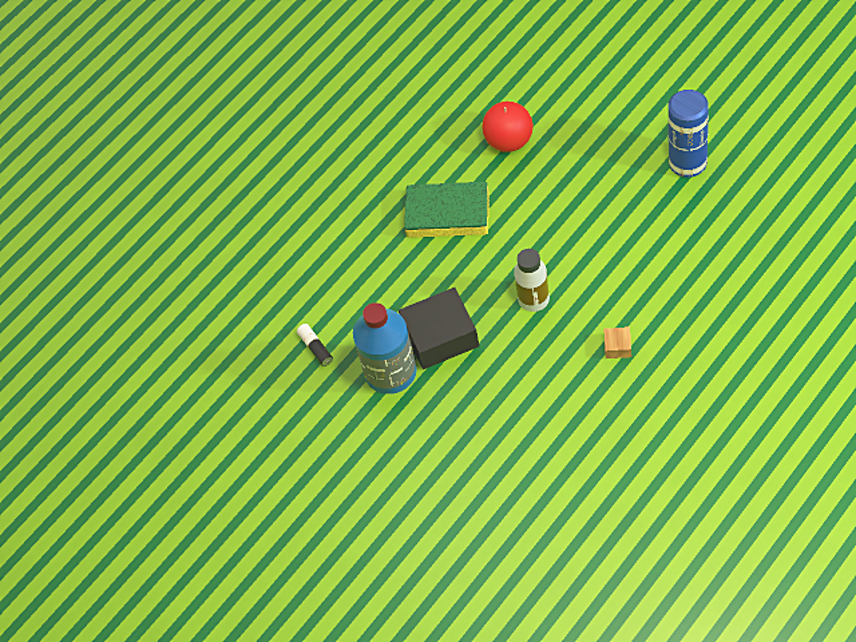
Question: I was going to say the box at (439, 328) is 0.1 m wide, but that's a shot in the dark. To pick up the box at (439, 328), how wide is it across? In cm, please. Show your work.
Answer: Depth ≈ 235.7 cm
Opposite edges: (410, 339), (468, 315)
Size in pixels = √((468 - 410)² + (339 - 315)²) = 63 px
Focal length ≈ 1800 px
Real size = depth · size in pixels / focal length = 235.7 · 63 / 1800 = 8.2 cm
